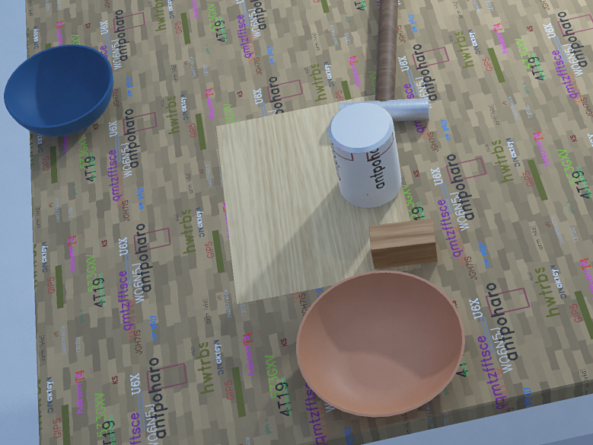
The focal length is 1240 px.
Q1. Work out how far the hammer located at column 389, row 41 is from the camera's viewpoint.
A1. 1.58 m, roughly.

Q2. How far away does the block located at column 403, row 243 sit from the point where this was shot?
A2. About 1.38 m from the camera.

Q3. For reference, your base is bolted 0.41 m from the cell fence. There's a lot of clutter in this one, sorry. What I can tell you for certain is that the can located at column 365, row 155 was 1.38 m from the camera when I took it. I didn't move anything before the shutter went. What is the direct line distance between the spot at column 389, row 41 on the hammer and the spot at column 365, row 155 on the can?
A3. Straight line: 0.26 m.

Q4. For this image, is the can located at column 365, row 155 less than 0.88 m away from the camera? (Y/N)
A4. N.

